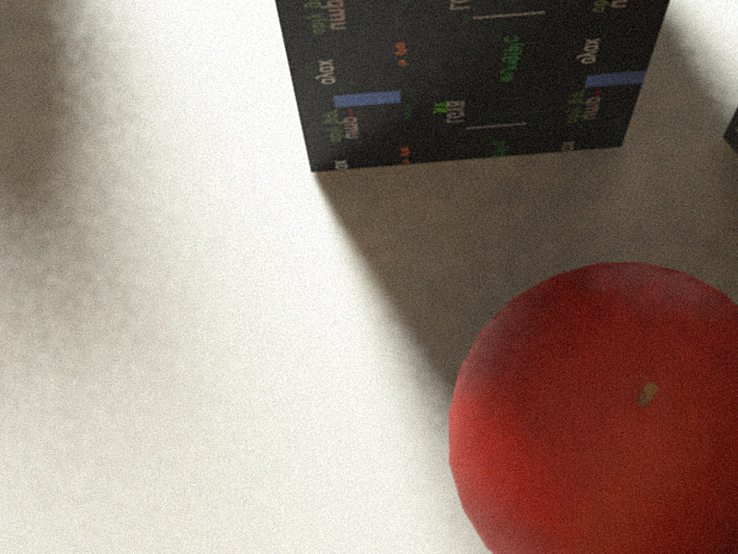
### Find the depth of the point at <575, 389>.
28 cm

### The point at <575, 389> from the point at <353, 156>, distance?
10.2 cm

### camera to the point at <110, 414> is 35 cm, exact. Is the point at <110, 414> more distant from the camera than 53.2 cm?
no

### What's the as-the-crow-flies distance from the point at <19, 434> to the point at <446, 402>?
10.1 cm

